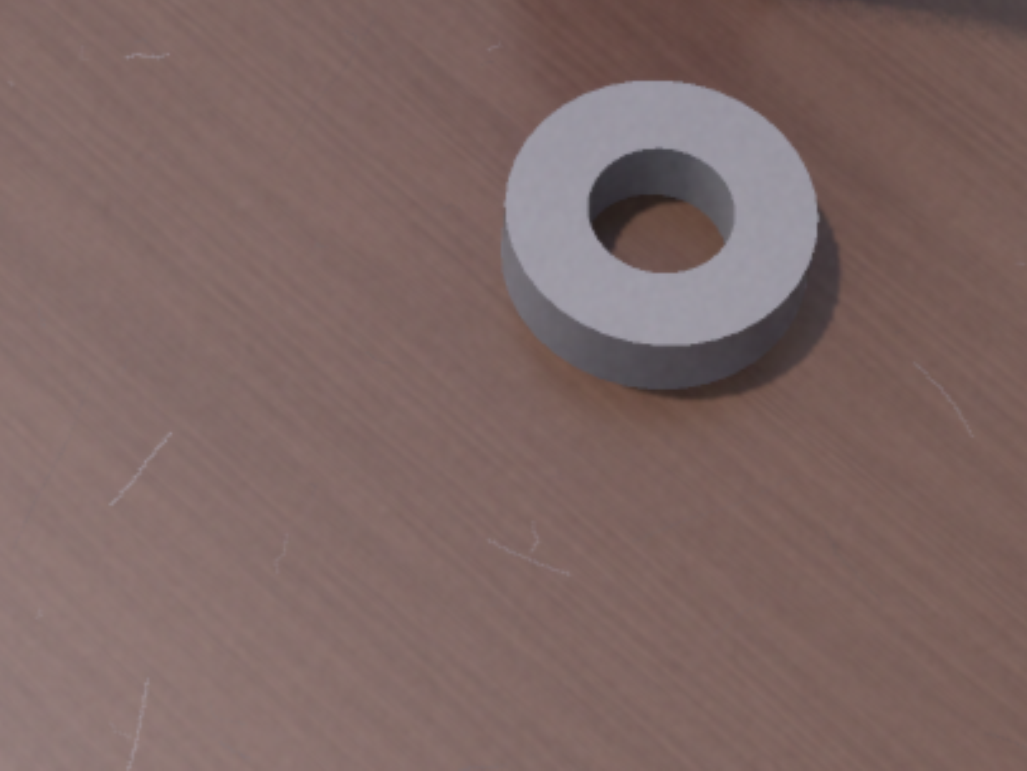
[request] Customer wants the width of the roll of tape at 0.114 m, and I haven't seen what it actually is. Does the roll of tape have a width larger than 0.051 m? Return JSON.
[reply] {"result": true}
